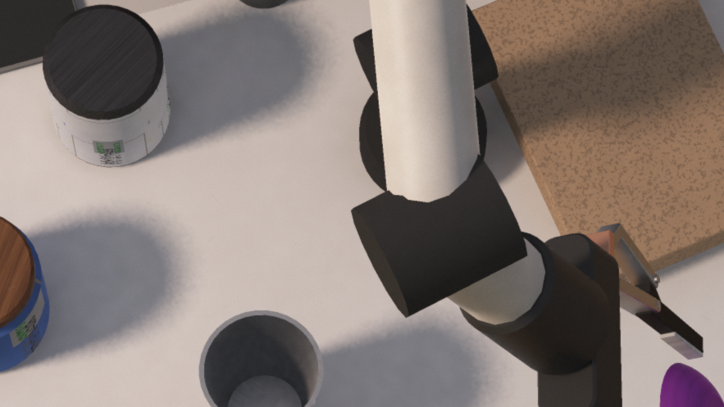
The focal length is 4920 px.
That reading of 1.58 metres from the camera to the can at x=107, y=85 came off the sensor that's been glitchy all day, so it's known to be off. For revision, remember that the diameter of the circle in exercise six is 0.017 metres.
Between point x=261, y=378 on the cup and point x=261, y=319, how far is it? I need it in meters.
0.1 metres
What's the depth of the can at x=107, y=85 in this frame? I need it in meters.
3 metres
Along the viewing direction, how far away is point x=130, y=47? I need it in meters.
3 metres
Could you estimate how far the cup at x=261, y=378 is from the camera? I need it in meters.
3.05 metres
